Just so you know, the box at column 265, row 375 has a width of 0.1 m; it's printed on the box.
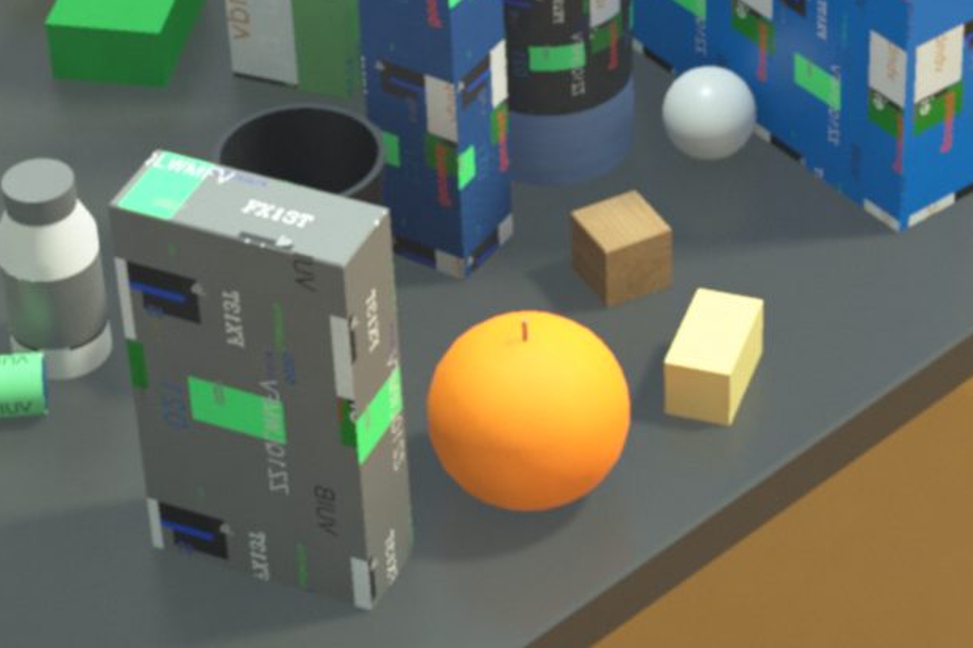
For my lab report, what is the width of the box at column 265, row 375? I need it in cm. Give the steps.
Physical span ~ 10.0 cm (given)
So the width is 10.0 cm.
